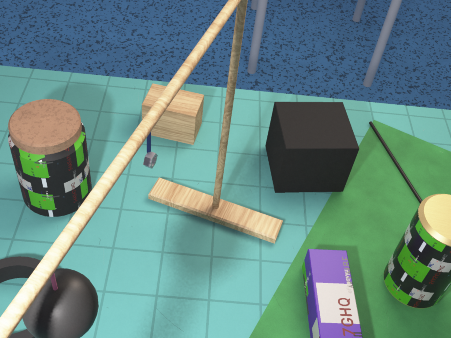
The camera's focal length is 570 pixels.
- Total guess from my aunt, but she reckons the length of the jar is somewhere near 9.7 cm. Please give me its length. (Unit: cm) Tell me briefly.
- Along its longest axis, the jar measures 13.3 cm.
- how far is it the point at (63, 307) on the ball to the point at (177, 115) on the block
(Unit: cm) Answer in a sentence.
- The Euclidean distance from the point at (63, 307) on the ball to the point at (177, 115) on the block measures 45.8 cm.
